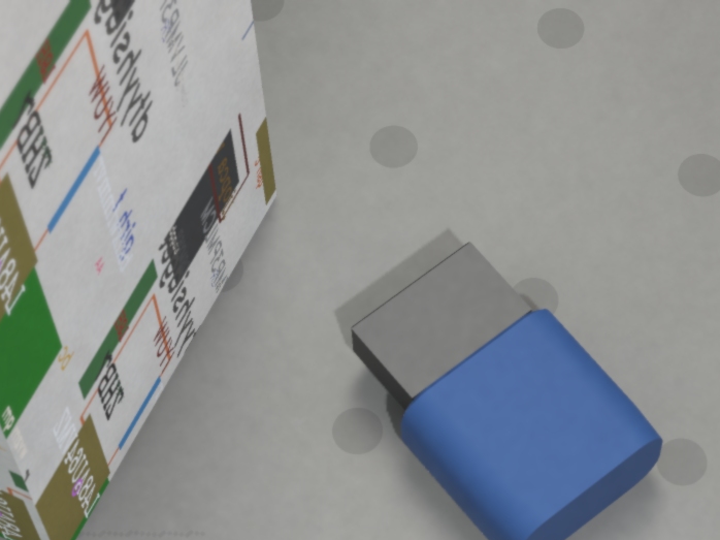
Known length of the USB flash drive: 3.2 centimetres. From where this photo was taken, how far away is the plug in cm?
33.4 centimetres

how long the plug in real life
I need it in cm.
4.1 centimetres

